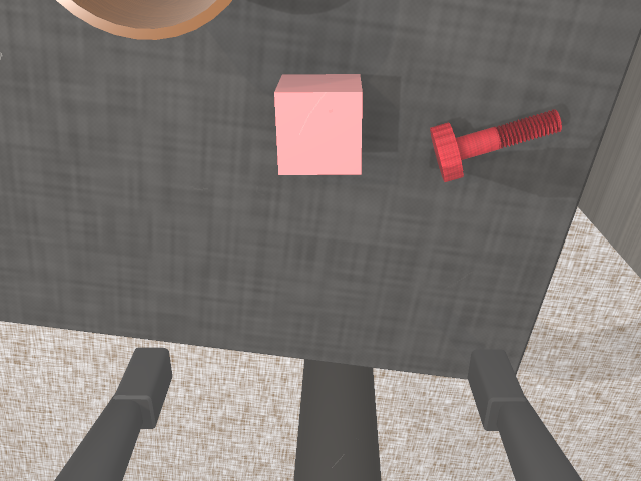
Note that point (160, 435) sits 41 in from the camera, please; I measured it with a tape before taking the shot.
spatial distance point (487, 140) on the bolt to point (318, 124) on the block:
2.4 in
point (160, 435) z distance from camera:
41 in
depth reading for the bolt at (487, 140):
8.1 in
